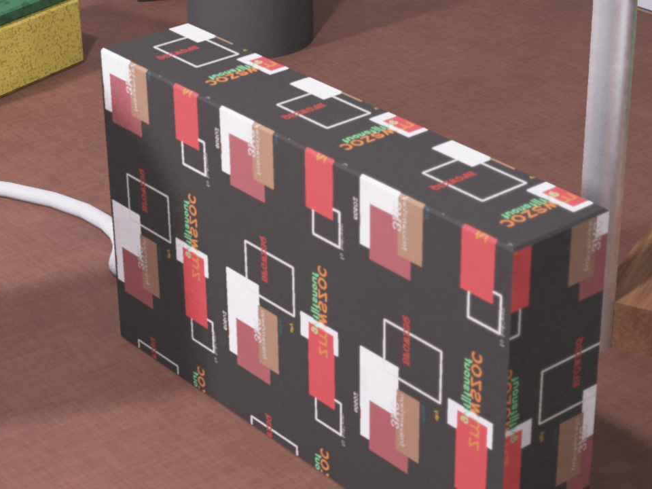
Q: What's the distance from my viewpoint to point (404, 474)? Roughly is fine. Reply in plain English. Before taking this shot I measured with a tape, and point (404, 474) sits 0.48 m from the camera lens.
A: You said it's 0.48 m.
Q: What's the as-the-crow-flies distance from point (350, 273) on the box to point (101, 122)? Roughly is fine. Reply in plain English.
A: I get 0.3 m.
